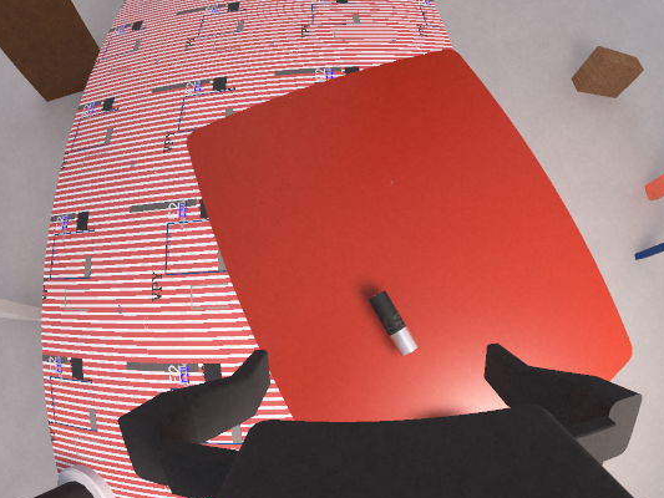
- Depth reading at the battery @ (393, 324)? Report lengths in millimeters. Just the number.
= 349
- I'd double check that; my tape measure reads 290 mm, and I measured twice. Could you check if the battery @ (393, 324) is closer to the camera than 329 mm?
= Yes.
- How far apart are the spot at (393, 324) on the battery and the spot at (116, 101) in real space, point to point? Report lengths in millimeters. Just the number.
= 428
